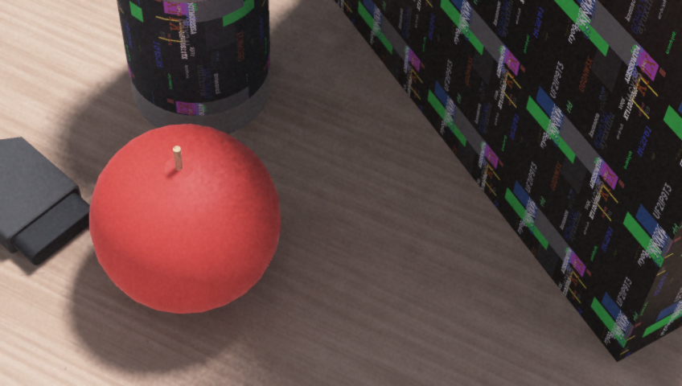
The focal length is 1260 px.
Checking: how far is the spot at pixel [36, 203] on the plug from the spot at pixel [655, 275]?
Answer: 22 cm.
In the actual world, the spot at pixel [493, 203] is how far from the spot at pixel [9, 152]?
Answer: 18 cm.
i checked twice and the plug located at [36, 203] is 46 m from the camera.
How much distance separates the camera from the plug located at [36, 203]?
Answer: 46 m can't be right. It looks like about 46 cm.
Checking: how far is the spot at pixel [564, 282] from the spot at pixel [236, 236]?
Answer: 12 cm.
